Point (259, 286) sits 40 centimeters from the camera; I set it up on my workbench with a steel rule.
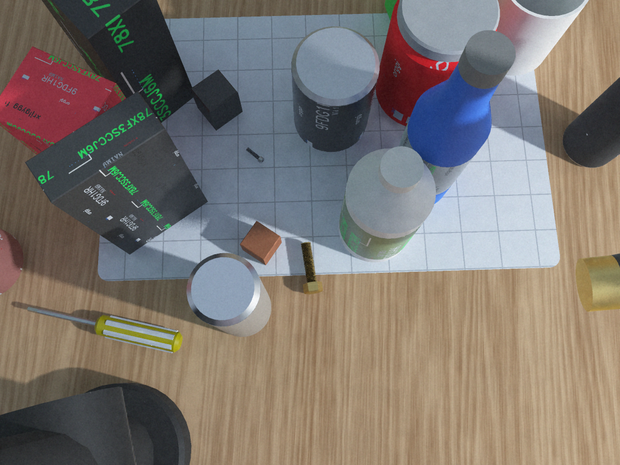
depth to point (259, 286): 40 centimeters.
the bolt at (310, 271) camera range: 52.2 centimeters.
